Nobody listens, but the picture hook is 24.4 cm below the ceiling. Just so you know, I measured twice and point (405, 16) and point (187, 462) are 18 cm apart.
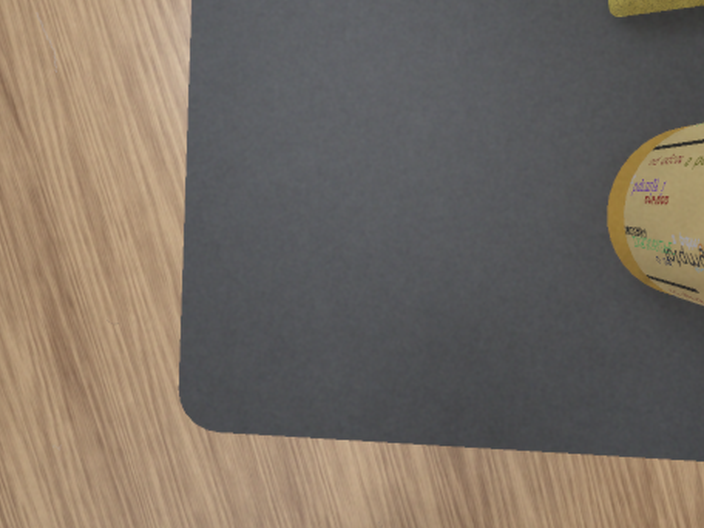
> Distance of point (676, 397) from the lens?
23.7 cm.
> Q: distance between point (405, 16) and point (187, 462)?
18 cm.
